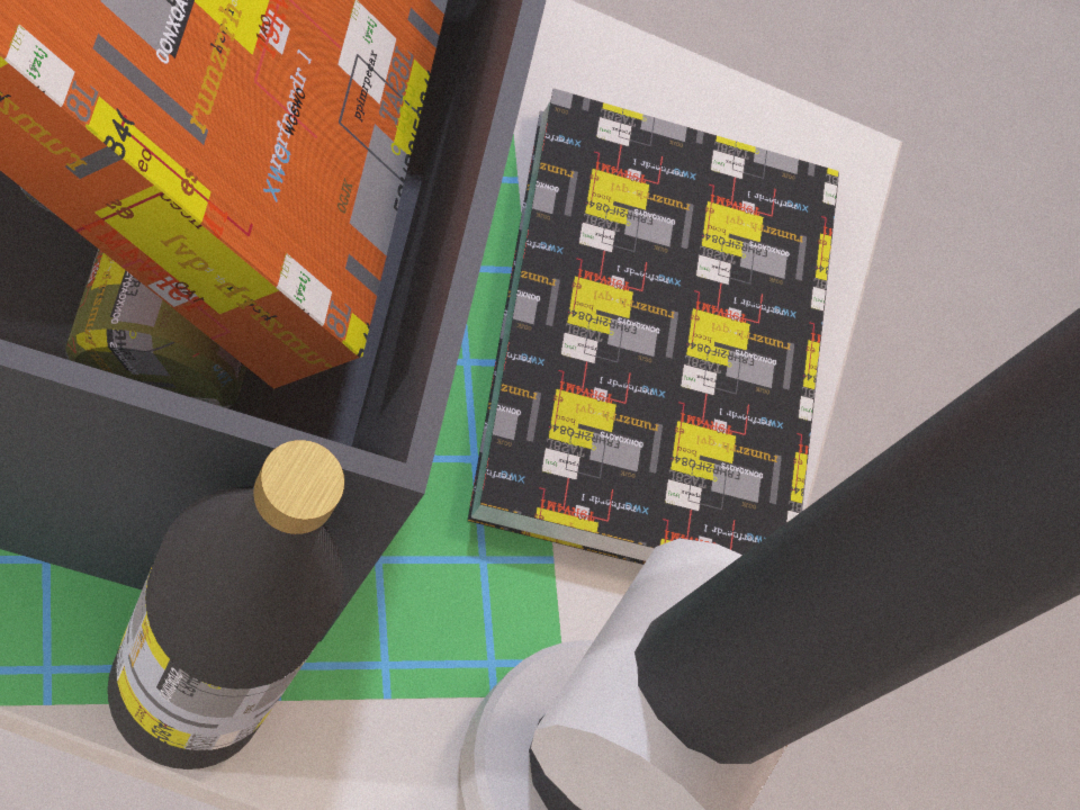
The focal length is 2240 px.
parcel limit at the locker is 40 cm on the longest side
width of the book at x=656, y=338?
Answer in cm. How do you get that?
Depth ≈ 119.1 cm
Endpoints: (504, 309), (816, 365)
Span in the image = √((816 - 504)² + (365 - 309)²) = 317 px
Actual span = depth · span in the image / focal length = 119.1 · 317 / 2240 = 16.9 cm
